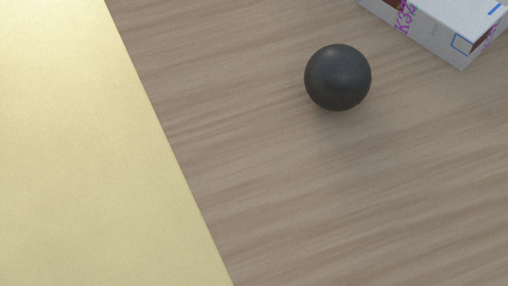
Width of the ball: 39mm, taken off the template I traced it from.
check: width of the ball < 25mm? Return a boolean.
false
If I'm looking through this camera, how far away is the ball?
approx. 436mm
